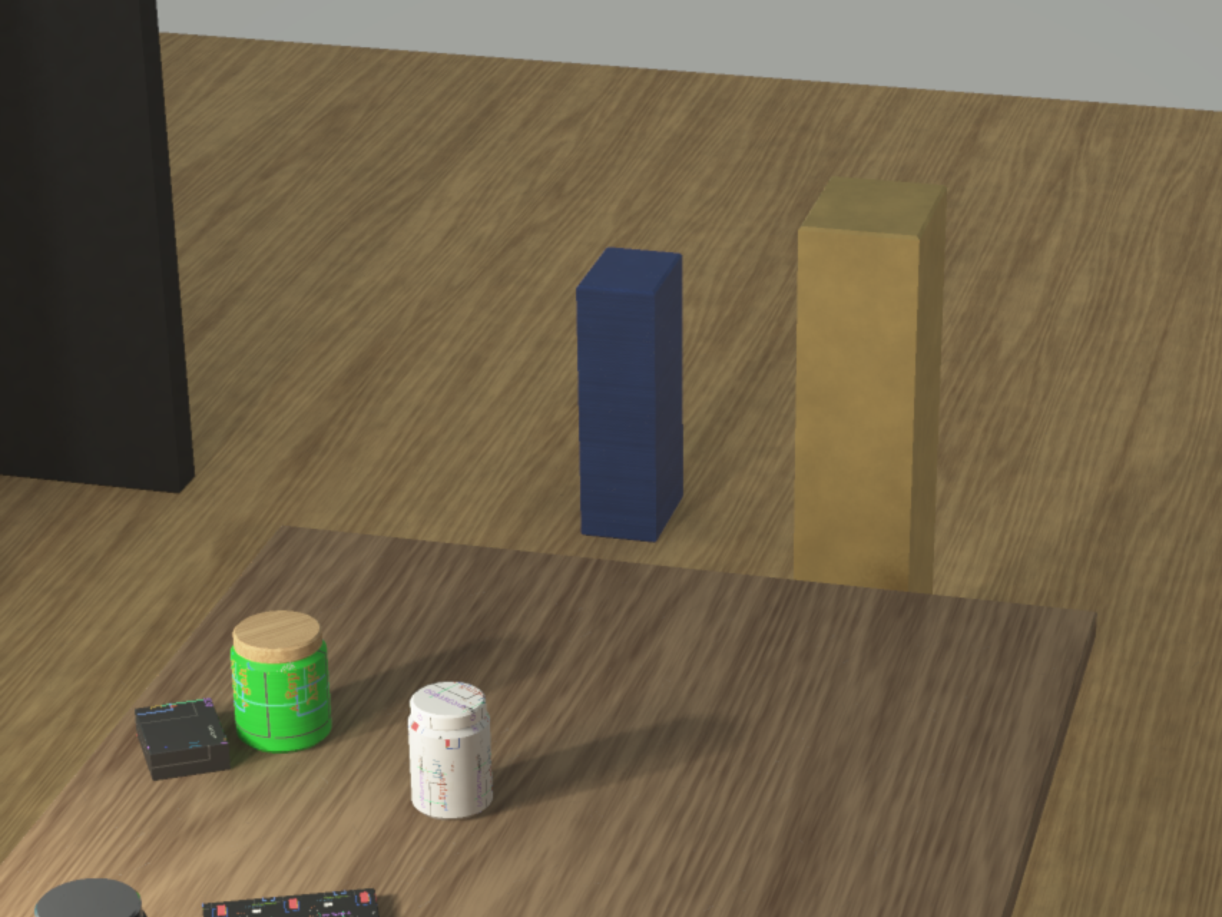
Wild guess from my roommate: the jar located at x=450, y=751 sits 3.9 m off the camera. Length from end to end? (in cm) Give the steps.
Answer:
Distance from the camera: about 279.3 cm
Opposite edges: (447, 682), (453, 819)
Apparent size = sqrt((453 - 447)^2 + (819 - 682)^2) = 137 px
Focal length: about 3300 px
Real size = distance from the camera * apparent size / focal length = 279.3 * 137 / 3300 = 11.6 cm
